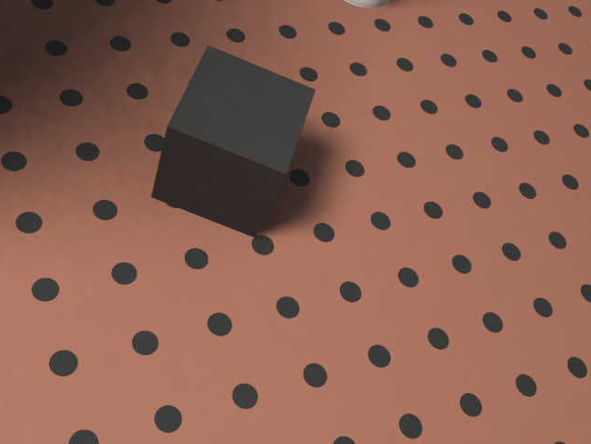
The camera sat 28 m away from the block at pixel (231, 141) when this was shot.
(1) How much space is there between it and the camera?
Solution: I think there's been a mix-up: it looks like 28.5cm, not 28 m.
